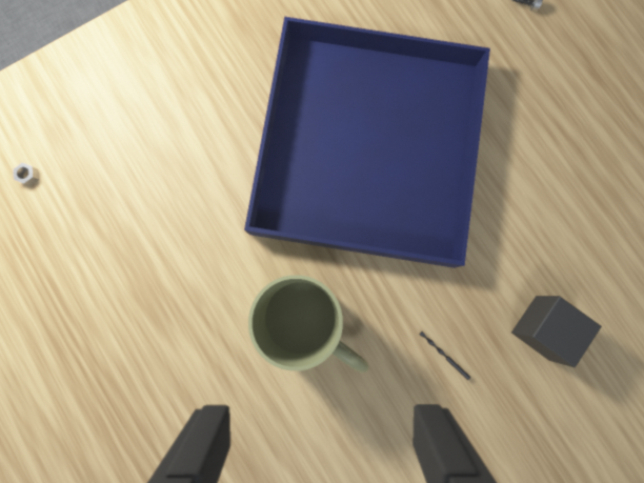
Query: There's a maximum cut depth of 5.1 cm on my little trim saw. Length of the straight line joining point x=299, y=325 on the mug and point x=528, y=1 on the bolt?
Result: 42.2 cm or so.
